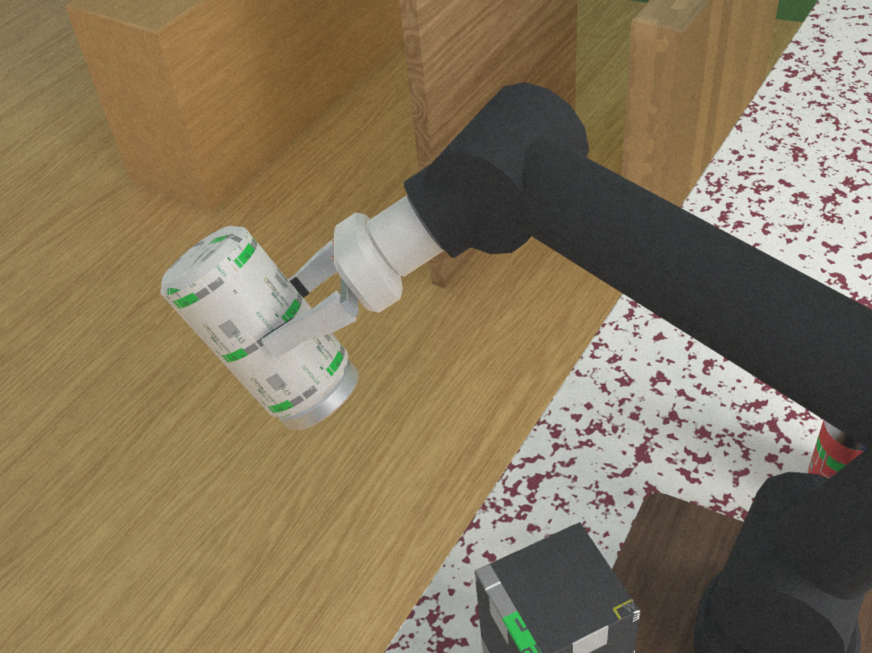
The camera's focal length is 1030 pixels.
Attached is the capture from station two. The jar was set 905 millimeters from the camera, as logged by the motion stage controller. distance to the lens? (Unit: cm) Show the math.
Depth ≈ 90.5 cm (from the question)
No estimate is needed, so the answer is 90.5 cm.
